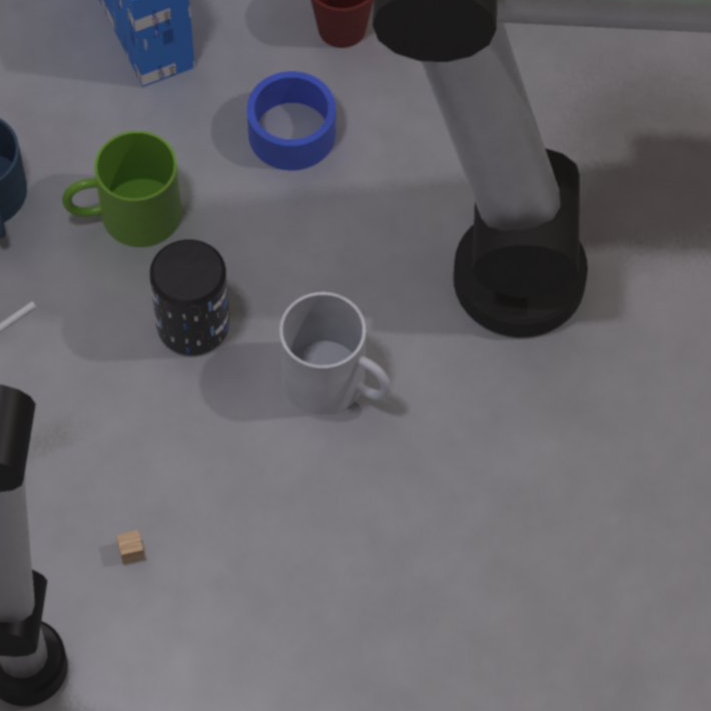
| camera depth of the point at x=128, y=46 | 2.64 m |
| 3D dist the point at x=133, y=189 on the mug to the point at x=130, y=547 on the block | 0.41 m |
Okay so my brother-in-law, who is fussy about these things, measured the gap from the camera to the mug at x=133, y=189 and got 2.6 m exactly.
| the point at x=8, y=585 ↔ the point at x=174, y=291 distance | 0.41 m |
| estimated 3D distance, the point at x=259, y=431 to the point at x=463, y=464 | 0.2 m |
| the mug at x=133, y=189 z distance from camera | 2.6 m |
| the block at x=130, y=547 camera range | 2.4 m |
